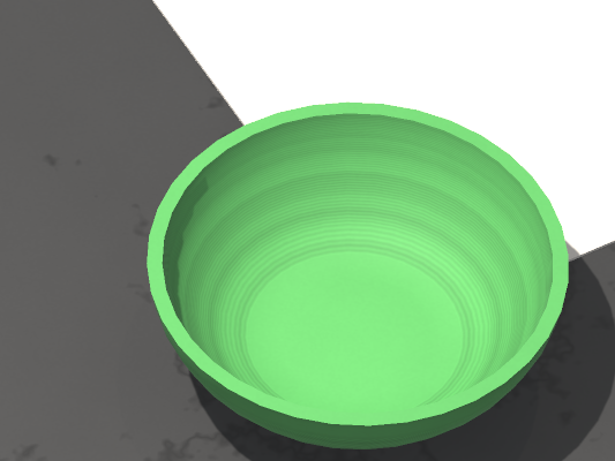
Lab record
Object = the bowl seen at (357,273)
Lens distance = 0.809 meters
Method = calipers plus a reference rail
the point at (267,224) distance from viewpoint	0.809 meters
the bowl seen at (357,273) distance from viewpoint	0.809 meters
